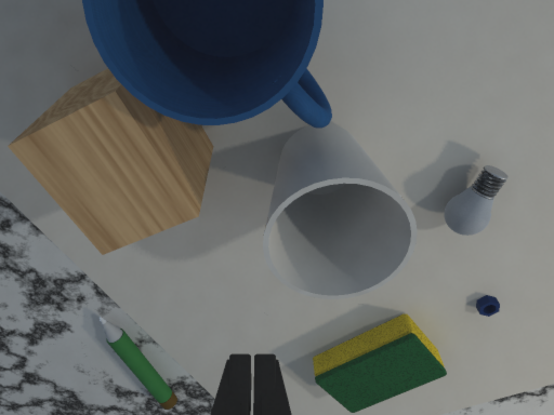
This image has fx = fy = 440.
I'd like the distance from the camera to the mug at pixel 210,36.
Around 259 millimetres

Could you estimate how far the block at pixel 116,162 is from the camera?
Around 212 millimetres

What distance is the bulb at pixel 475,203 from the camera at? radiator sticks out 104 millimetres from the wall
Around 305 millimetres

